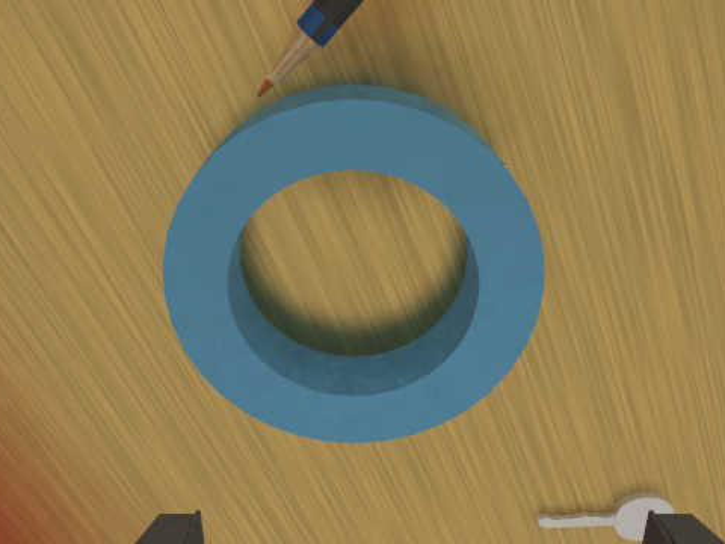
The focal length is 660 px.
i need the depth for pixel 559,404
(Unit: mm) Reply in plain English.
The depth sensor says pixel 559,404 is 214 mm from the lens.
From what you told me, 214 mm.
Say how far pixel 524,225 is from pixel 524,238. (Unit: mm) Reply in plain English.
3 mm
